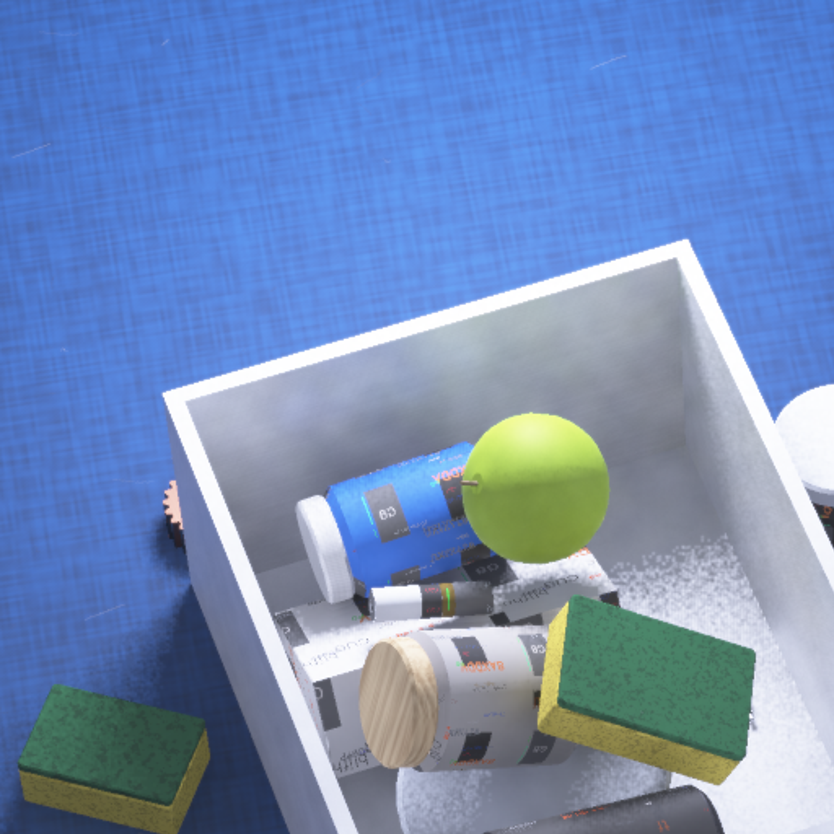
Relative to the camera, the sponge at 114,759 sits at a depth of 3.47 metres.
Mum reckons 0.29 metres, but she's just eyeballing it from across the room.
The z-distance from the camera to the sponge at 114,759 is 3.47 metres.
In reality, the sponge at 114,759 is 0.07 metres wide.
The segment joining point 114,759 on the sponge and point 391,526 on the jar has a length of 0.2 metres.
